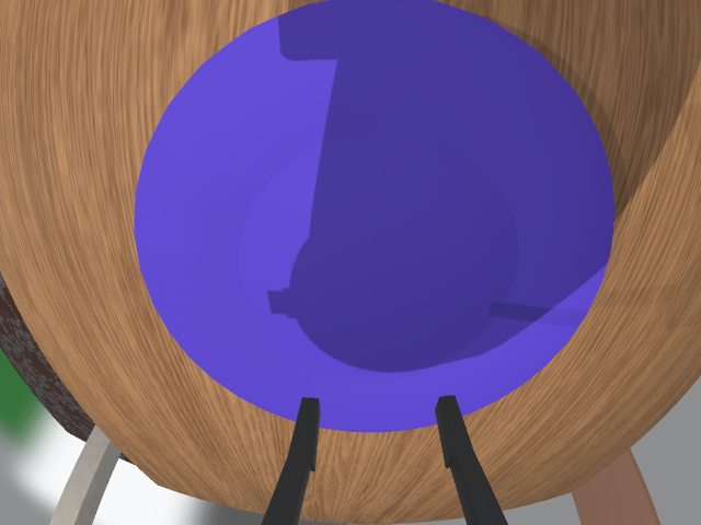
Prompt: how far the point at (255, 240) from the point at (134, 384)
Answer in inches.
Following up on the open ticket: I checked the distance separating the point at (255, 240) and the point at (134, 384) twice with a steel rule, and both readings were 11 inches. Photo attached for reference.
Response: 11 inches

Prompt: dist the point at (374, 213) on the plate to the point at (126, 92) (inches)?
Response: 6.8 inches

